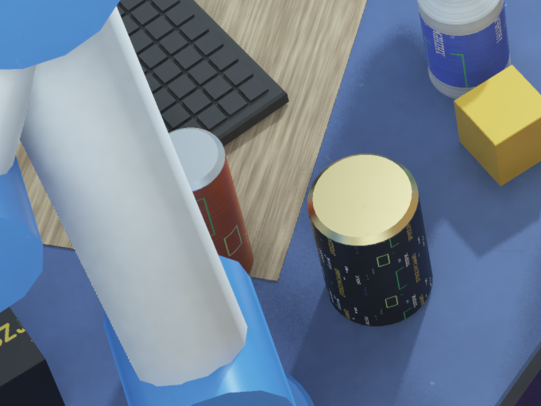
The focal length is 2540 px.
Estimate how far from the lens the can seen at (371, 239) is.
1.67 m

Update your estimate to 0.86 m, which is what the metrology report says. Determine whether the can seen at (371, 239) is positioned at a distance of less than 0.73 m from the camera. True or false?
false

